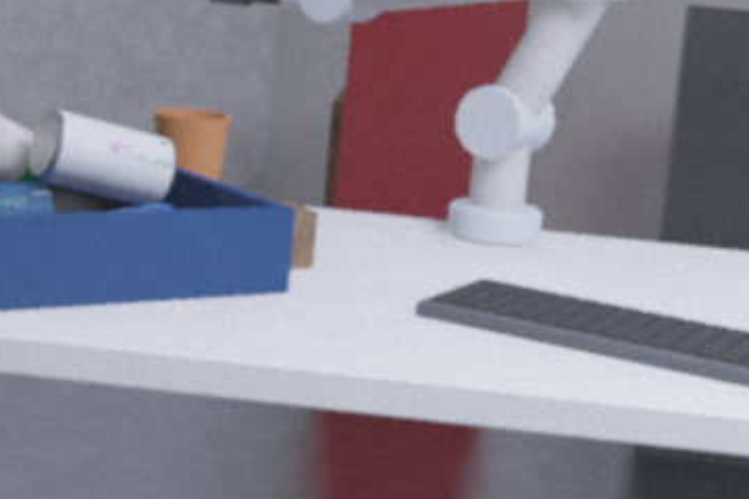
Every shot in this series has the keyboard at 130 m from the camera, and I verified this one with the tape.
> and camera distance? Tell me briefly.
About 134cm, going by the photo. Is 130 m a typo?
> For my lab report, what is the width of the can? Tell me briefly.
Just about 6cm.
